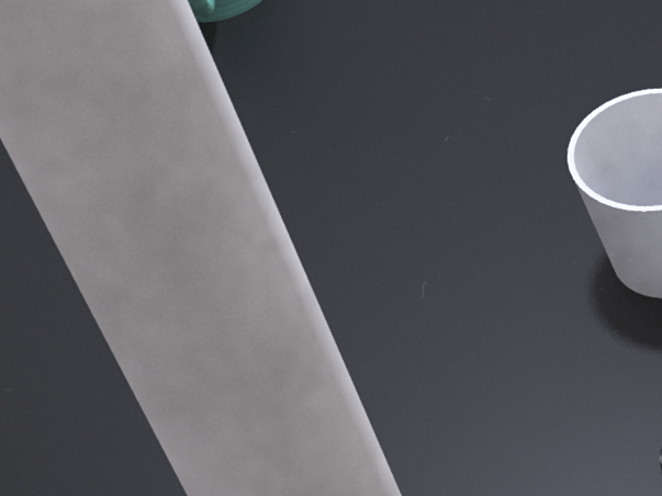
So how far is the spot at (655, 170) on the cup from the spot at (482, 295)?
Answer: 11.2 cm
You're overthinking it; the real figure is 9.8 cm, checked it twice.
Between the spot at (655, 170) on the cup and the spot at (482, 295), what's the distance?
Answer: 9.8 cm
